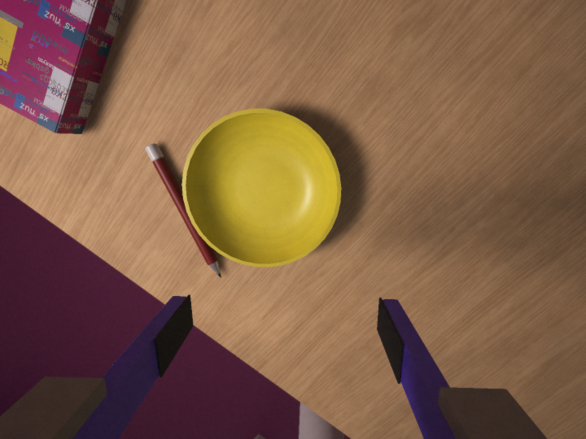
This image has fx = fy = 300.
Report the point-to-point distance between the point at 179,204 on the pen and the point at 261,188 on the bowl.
Roughly 73mm.
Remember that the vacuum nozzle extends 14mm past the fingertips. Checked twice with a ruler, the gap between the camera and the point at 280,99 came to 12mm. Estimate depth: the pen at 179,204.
Around 258mm.
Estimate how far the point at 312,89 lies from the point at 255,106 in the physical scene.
About 48mm, straight-line.
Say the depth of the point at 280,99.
That 12mm doesn't fit this picture. I'd estimate 241mm.
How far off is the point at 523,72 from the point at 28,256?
Around 1663mm, point to point.
